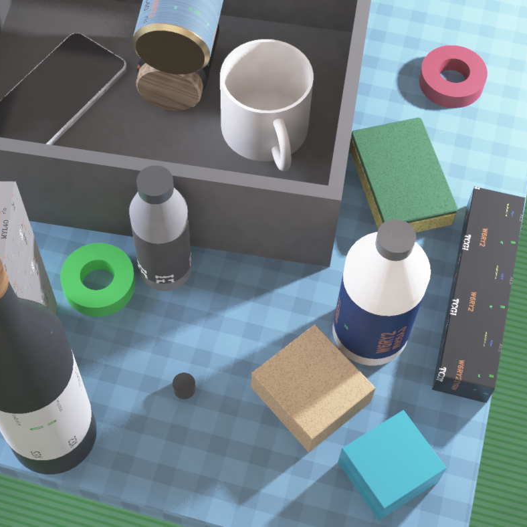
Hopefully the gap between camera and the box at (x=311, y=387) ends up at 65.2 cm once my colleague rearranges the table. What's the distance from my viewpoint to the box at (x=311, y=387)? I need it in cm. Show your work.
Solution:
Real size ≈ 7.9 cm
Edge pixels: (277, 417), (345, 356)
Size in pixels = √((345 − 277)² + (417 − 356)²) = 91 px
Focal length ≈ 1040 px
Depth = focal length × real size / size in pixels = 1040 × 7.9 / 91 = 90.3 cm
